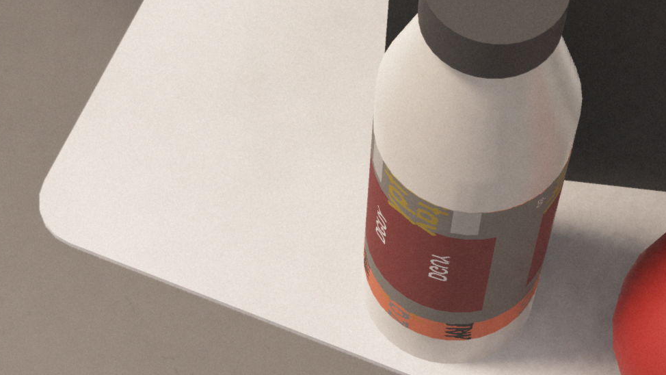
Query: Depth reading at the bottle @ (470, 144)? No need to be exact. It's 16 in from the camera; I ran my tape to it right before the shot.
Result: It's 16 in.
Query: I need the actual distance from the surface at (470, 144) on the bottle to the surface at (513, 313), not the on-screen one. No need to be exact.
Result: I get 3 in.
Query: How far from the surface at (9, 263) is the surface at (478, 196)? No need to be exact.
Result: 34 in
